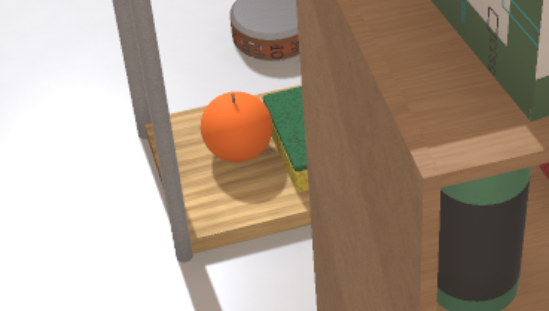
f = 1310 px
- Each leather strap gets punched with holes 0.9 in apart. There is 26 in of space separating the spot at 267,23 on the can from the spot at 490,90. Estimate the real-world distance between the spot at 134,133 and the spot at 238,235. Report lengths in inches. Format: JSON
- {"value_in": 6.8}
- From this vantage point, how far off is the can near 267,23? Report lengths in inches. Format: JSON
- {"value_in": 50.1}
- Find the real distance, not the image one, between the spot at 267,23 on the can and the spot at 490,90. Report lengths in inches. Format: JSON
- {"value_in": 26}
